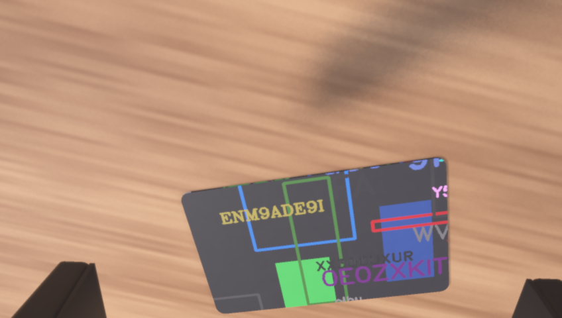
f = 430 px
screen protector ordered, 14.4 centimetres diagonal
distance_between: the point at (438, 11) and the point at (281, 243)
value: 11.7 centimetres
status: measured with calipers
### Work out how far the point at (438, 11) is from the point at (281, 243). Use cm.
The distance from the point at (438, 11) to the point at (281, 243) is 11.7 centimetres.

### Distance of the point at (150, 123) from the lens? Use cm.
Along the camera's viewing axis, the point at (150, 123) is 17.9 centimetres out.

